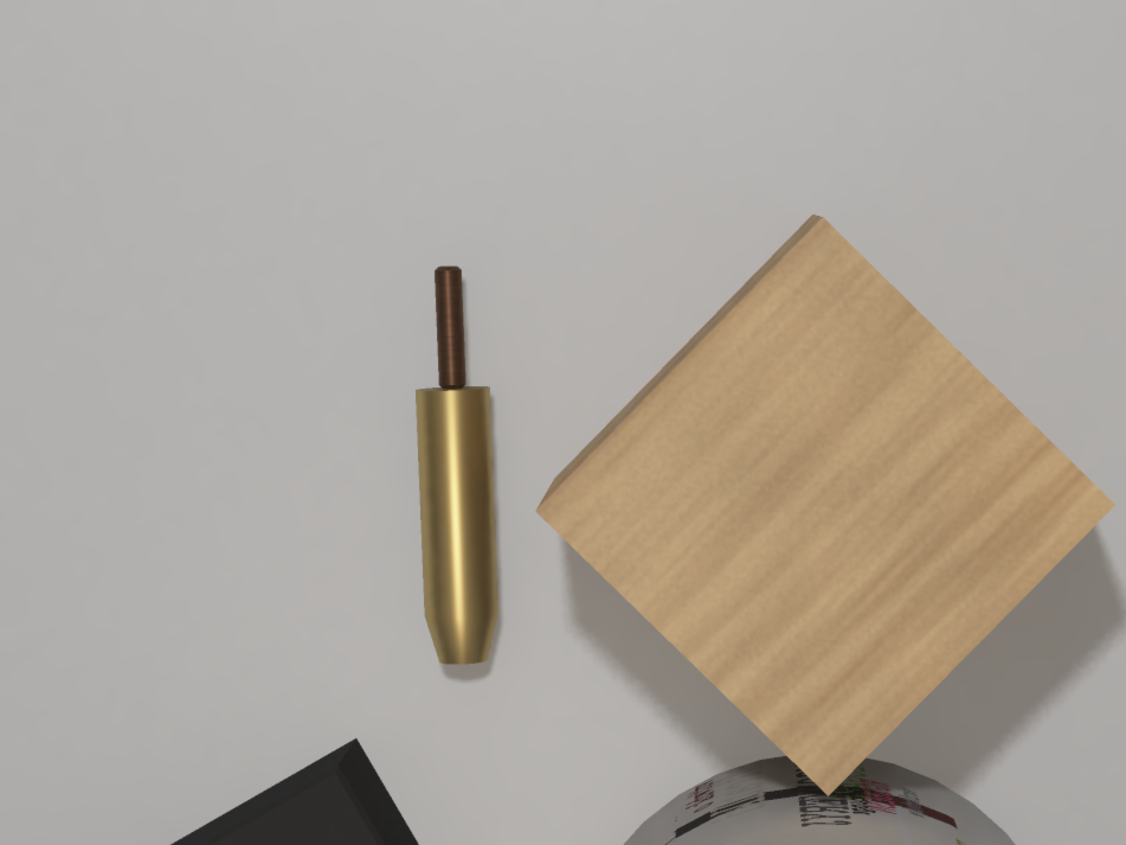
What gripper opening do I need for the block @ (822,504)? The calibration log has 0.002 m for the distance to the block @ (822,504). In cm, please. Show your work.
0.002 m can't be right, so I'll go by the picture.
Distance ≈ 48.4 cm
Endpoints: (673, 358), (970, 650)
Size in the image = √((970 - 673)² + (650 - 358)²) = 417 px
Focal length ≈ 3610 px
Physical size = distance · size in the image / focal length = 48.4 · 417 / 3610 = 5.6 cm
